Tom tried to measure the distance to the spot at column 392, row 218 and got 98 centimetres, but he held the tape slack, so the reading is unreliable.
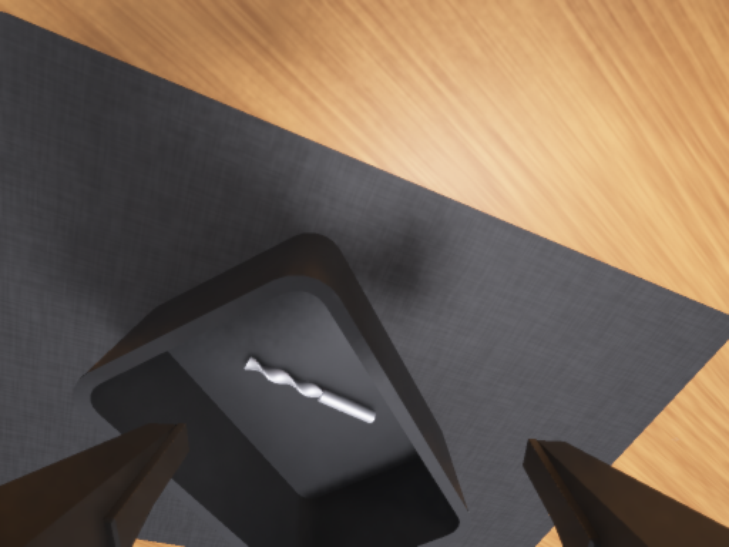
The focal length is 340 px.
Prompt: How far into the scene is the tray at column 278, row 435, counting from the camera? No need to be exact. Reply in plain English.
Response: It's 17 centimetres away.

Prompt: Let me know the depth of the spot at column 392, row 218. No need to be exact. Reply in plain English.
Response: The spot at column 392, row 218 sits about 13 centimetres away.

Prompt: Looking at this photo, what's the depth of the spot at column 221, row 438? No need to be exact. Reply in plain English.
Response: About 16 centimetres.

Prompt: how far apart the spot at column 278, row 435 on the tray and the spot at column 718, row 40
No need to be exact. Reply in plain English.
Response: The distance is about 24 centimetres.

